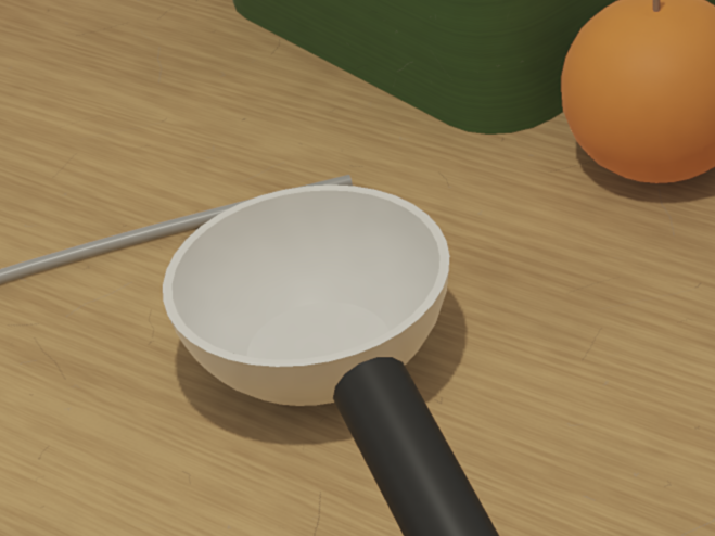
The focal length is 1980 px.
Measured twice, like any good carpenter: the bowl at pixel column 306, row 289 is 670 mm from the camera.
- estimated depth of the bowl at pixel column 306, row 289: 670 mm
